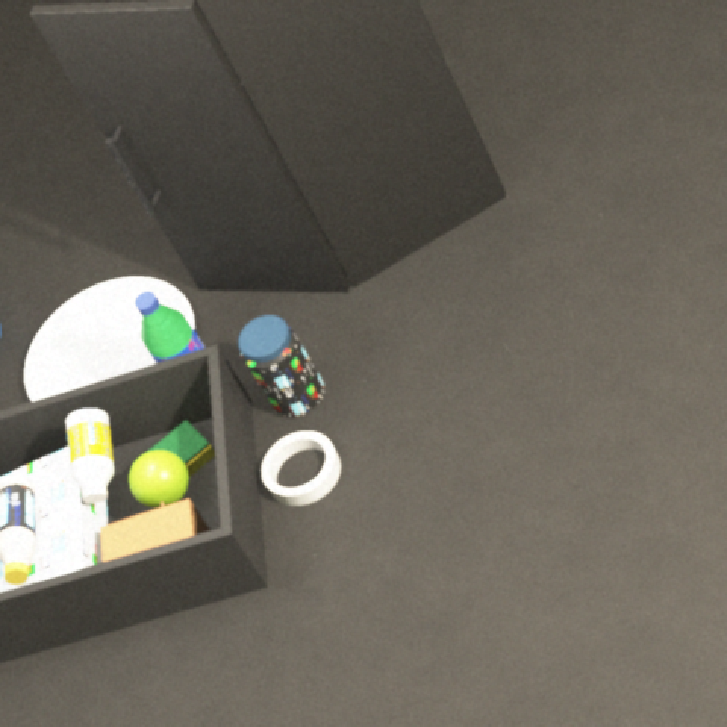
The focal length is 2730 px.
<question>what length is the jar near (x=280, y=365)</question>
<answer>0.14 m</answer>
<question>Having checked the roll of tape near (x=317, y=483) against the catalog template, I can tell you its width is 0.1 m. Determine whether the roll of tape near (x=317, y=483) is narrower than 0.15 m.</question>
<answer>yes</answer>
